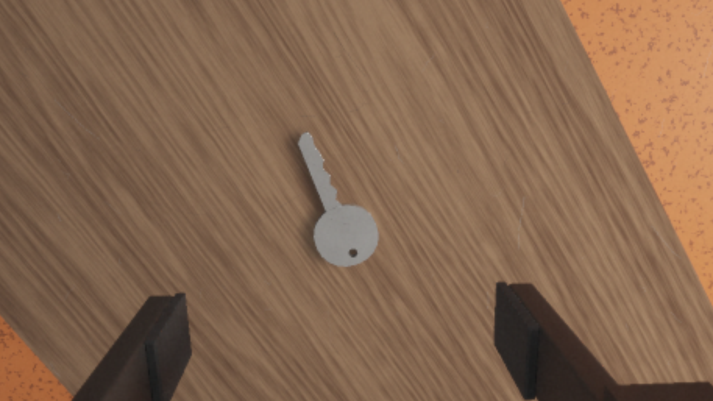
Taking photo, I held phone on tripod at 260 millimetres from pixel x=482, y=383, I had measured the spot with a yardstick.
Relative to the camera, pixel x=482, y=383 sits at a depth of 260 millimetres.
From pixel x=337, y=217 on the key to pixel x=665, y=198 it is 145 millimetres.
